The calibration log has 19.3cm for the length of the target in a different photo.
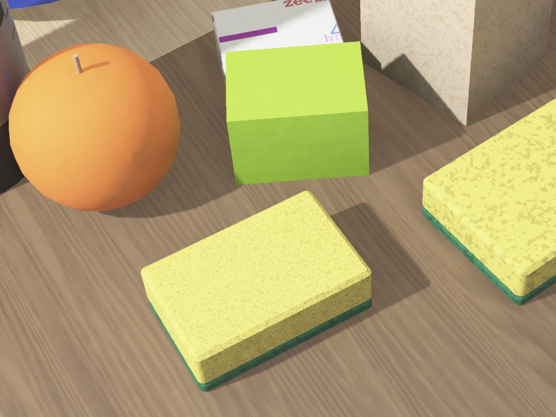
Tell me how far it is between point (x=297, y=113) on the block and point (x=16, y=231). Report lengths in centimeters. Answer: 14.9 cm
